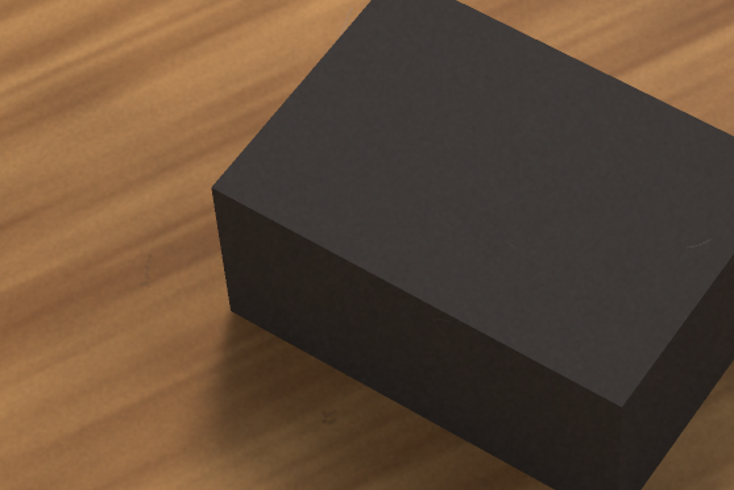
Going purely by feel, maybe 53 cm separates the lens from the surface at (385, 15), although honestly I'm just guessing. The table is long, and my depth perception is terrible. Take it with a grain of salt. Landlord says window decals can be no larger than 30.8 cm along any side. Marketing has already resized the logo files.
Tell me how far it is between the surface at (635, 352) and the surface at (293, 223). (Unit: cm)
About 4.9 cm
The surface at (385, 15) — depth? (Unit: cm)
About 40.9 cm
